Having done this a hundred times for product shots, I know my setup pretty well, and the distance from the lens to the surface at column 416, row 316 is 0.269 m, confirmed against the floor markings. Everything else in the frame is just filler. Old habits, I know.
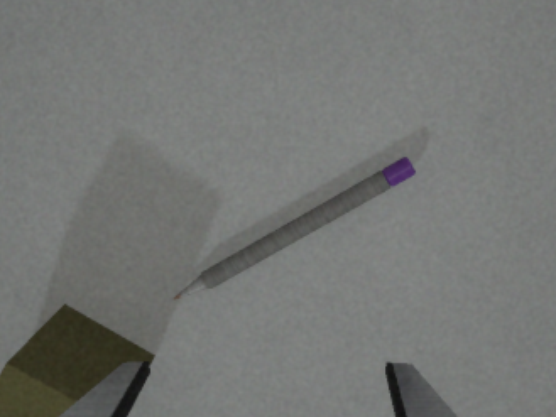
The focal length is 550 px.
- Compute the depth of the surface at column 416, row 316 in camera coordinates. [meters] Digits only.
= 0.269
